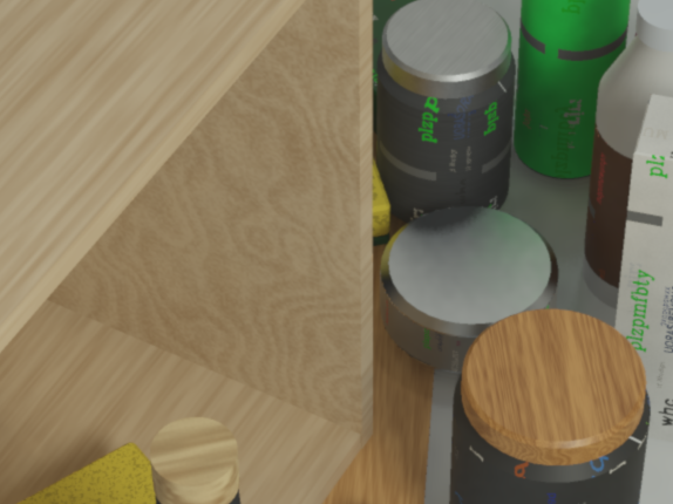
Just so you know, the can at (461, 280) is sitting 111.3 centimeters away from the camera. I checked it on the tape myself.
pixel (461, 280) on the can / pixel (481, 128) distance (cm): 7.4
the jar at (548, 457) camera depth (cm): 95.5
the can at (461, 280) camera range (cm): 111.3
